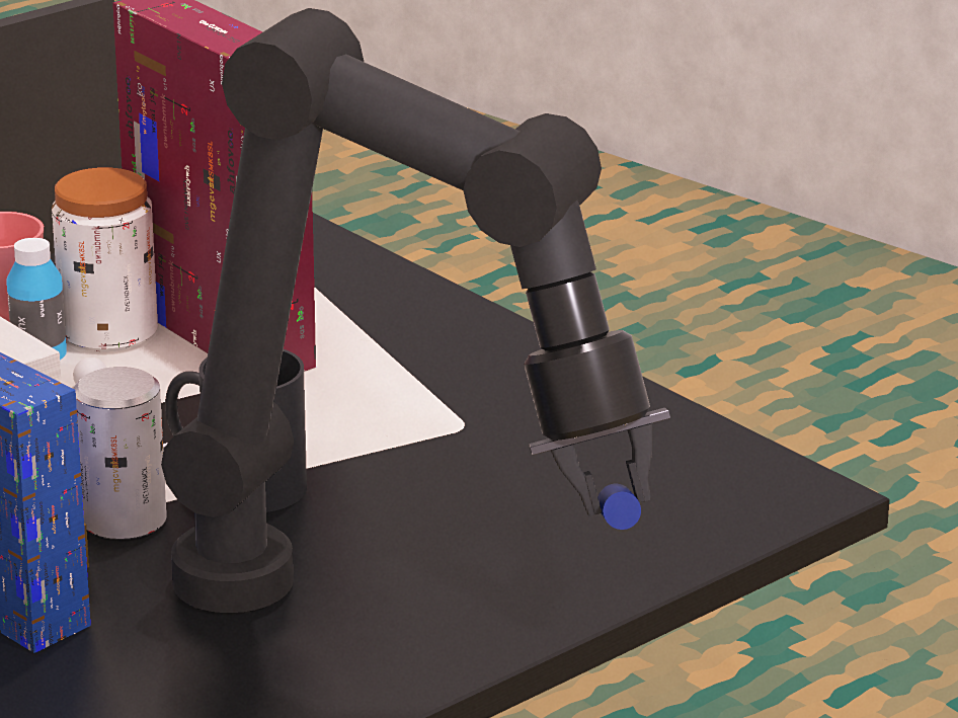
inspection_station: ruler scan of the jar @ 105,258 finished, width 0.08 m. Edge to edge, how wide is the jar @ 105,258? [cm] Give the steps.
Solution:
Physical size = 8.0 cm (given)
So the width is 8.0 cm.
